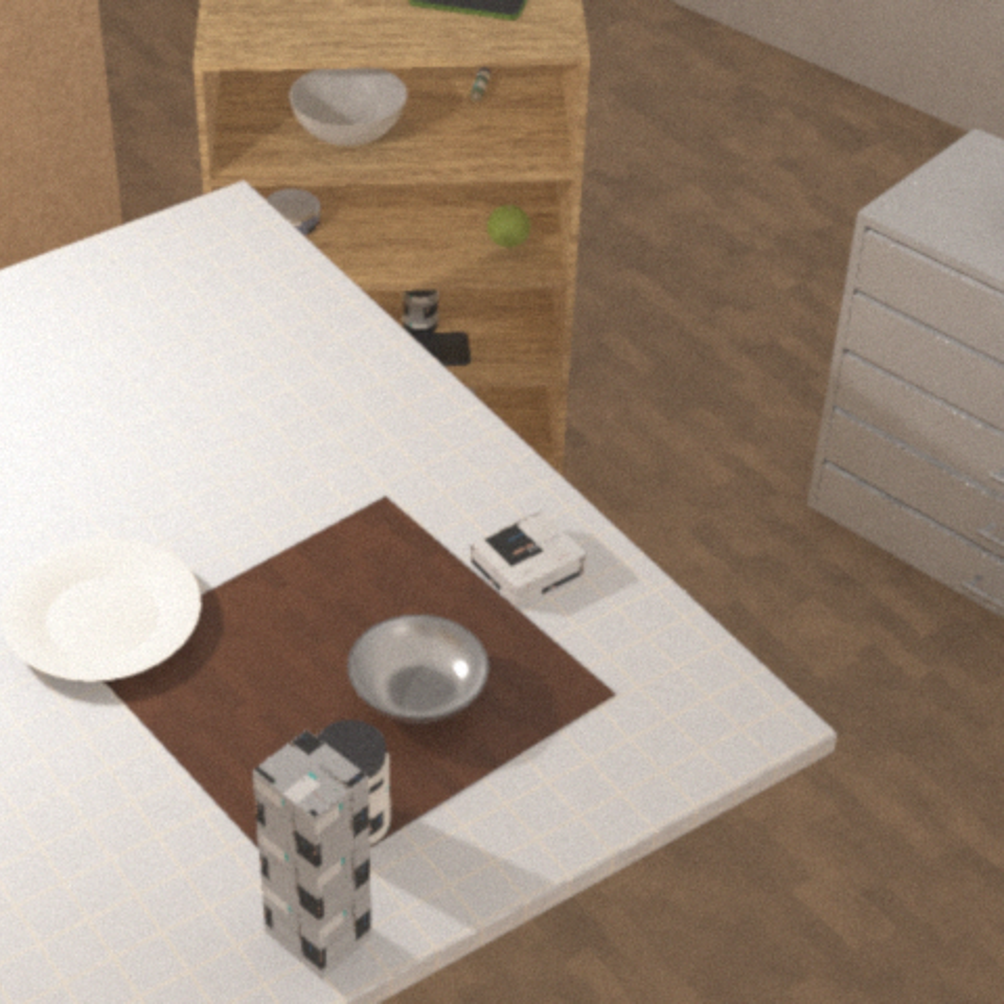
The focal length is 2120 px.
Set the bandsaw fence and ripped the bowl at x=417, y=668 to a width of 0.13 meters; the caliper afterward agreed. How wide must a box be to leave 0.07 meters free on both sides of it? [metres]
0.27
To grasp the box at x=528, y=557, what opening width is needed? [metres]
0.09
